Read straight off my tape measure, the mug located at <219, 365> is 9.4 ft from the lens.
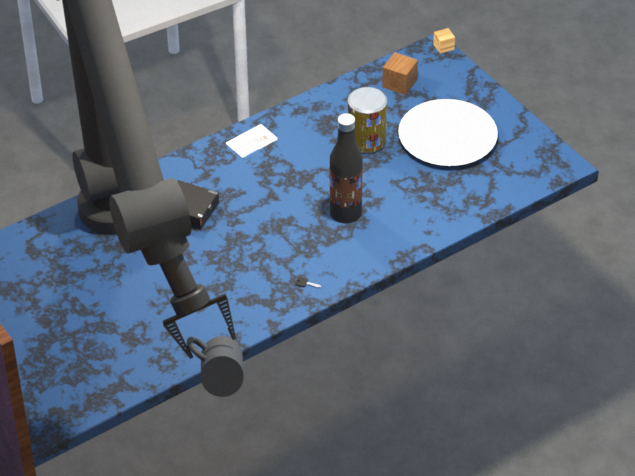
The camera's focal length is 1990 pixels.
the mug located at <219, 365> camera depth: 9.4 ft
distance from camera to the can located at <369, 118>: 11.1 ft
